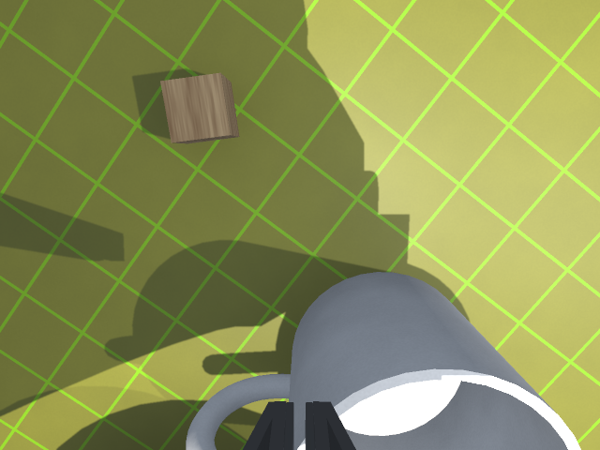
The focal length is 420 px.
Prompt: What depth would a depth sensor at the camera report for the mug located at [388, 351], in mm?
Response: 122

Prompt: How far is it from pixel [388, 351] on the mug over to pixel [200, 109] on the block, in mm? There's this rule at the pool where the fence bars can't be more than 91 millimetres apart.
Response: 110

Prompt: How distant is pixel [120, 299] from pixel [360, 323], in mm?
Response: 119

